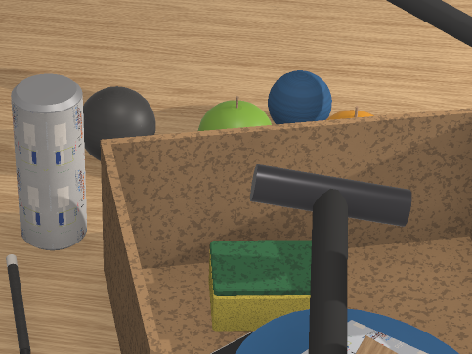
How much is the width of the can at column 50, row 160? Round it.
5 cm
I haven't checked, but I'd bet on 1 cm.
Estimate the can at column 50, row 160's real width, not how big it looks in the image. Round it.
5 cm
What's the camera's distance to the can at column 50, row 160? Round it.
99 cm
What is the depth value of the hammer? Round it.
84 cm
